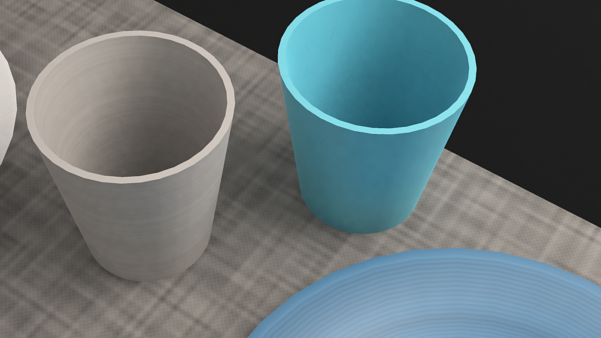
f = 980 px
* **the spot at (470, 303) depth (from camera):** 16.5 inches
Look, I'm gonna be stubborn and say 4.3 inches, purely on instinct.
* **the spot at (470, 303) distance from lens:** 16.5 inches
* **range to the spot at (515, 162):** 39.3 inches
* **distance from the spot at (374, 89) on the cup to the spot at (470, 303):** 4.4 inches
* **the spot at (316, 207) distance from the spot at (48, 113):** 5 inches
